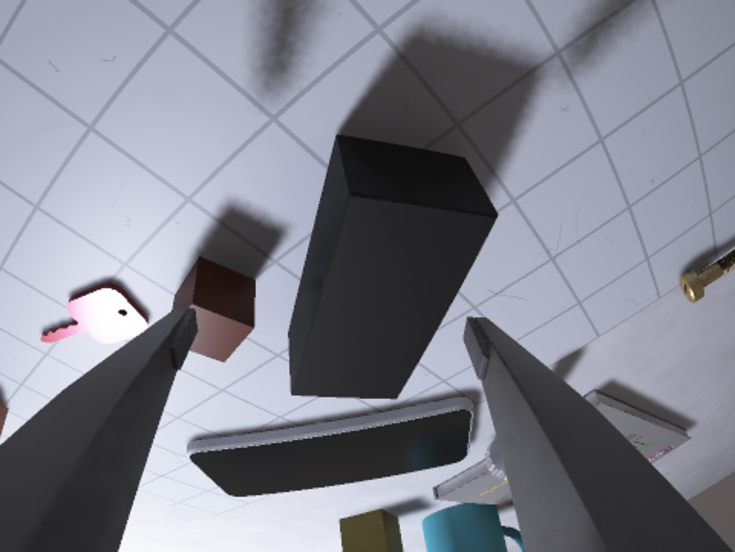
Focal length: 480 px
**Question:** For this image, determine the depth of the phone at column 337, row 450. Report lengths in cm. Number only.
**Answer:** 25.2

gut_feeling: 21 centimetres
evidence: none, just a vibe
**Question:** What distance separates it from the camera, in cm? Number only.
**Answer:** 25.2

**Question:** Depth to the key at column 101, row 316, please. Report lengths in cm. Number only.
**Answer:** 16.4

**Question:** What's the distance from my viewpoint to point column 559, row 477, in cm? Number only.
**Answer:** 6.7

